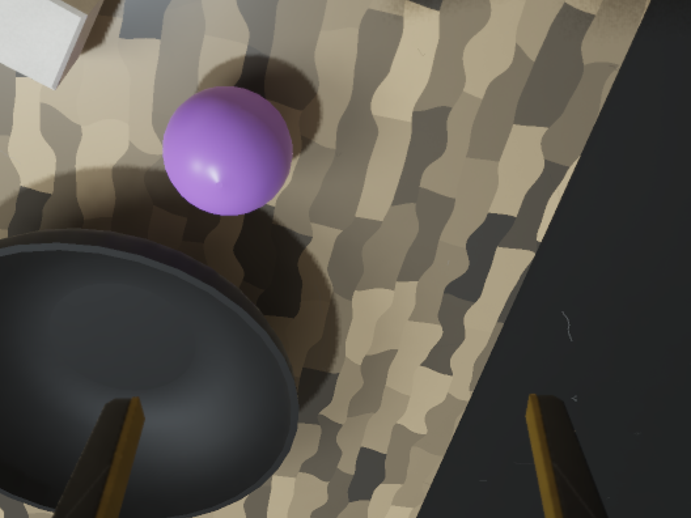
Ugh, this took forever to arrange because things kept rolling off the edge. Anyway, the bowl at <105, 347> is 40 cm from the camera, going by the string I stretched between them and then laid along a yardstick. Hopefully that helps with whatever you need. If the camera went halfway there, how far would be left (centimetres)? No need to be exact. That comes to 20 cm.
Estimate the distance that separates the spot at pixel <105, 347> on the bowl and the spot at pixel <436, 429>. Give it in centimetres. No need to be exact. Taking depth into account, the spot at pixel <105, 347> on the bowl and the spot at pixel <436, 429> are 18 cm apart.
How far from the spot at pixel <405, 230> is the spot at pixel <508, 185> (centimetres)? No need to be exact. The 3D distance between the spot at pixel <508, 185> and the spot at pixel <405, 230> comes to 5 cm.
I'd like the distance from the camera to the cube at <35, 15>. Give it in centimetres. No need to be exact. Measured from the camera, the cube at <35, 15> is 27 cm away.
